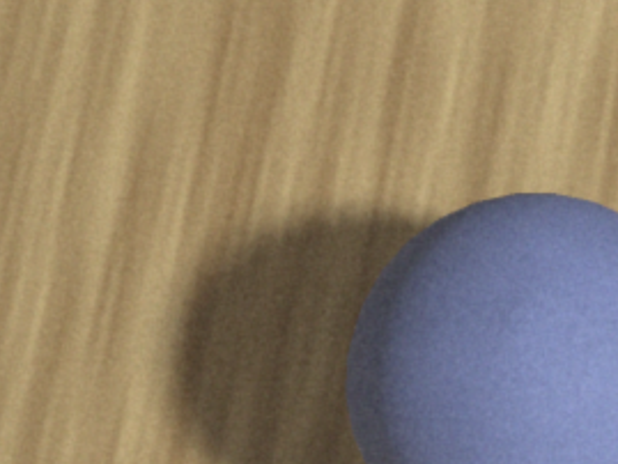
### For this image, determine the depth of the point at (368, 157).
513 millimetres

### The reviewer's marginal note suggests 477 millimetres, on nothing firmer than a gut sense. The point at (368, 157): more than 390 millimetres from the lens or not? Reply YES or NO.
YES

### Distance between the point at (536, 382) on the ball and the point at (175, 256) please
94 millimetres

